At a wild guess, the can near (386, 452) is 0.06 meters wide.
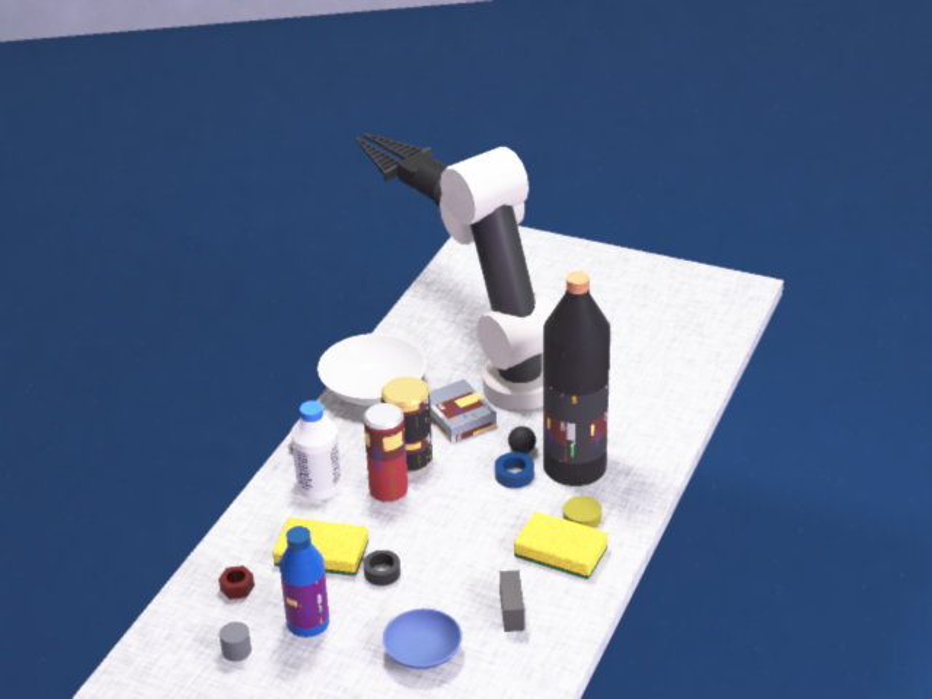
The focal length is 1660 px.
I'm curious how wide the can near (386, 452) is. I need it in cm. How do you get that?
Depth ≈ 218.8 cm
Opposite edges: (366, 454), (405, 451)
Span in pixels = √((405 - 366)² + (454 - 451)²) = 39 px
True span = depth · span in pixels / focal length = 218.8 · 39 / 1660 = 5.1 cm
